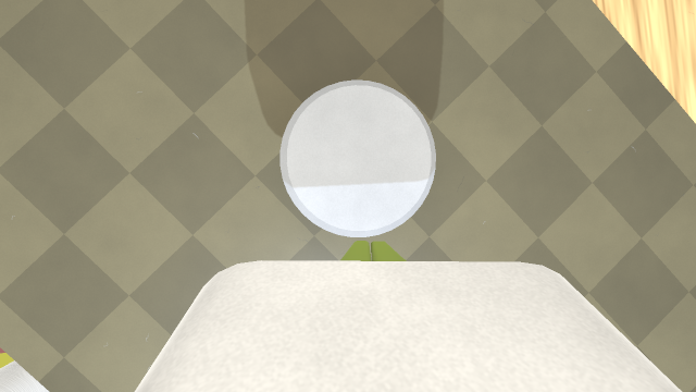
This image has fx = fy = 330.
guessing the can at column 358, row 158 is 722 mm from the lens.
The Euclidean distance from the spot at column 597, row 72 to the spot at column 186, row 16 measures 267 mm.
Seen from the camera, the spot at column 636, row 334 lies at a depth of 226 mm.
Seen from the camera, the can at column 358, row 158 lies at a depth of 173 mm.
